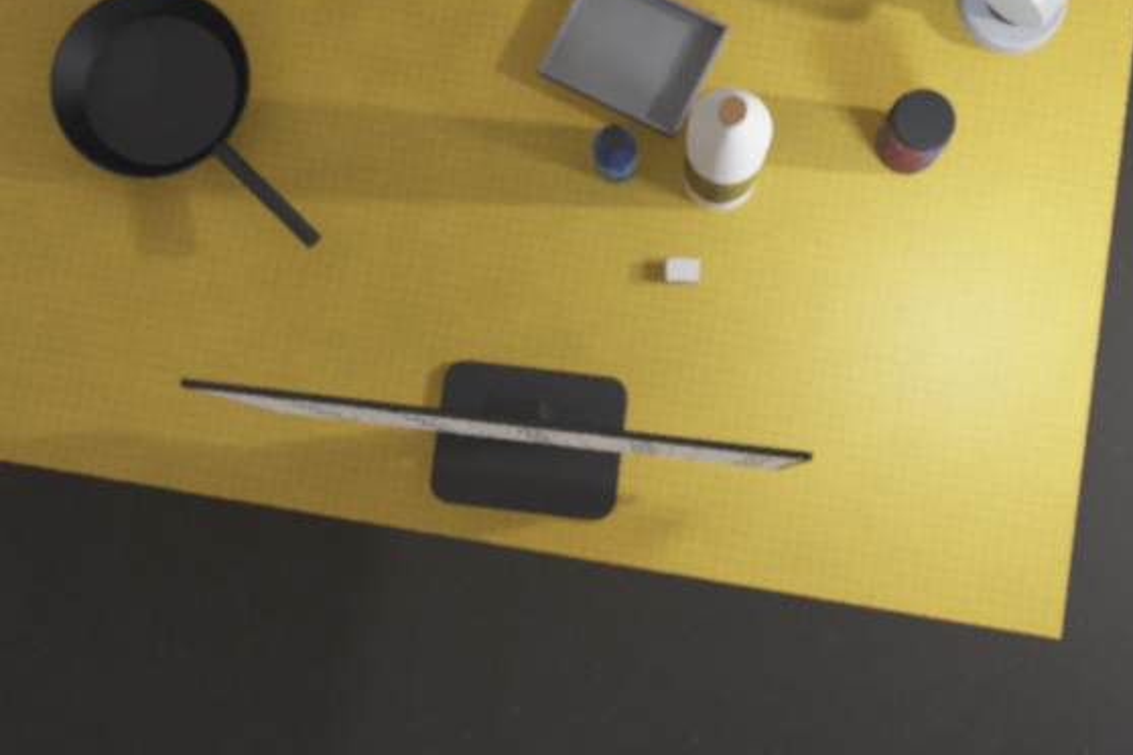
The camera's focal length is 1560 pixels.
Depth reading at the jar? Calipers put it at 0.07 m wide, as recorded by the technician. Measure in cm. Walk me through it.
True size = 7.0 cm (your figure)
Opposite edges: (889, 112), (941, 151)
Apparent size = √((941 − 889)² + (151 − 112)²) = 65 px
Distance = focal length × true size / apparent size = 1560 × 7.0 / 65 = 168.0 cm
